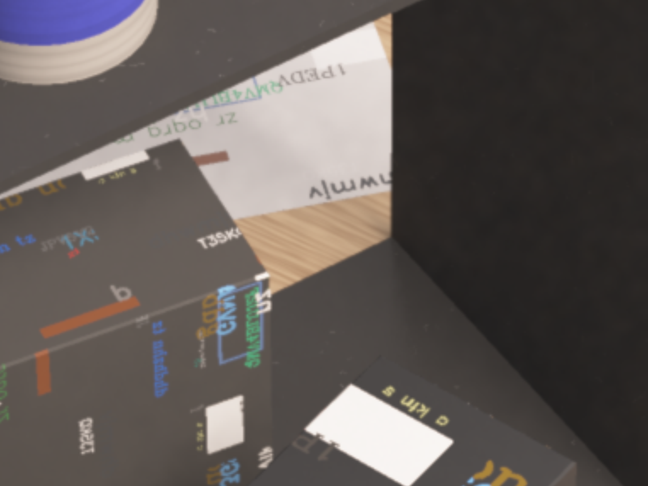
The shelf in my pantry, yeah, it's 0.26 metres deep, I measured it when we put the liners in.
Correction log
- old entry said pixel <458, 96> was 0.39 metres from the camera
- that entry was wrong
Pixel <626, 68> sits 1.89 metres from the camera.
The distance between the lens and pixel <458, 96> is 2.01 metres.
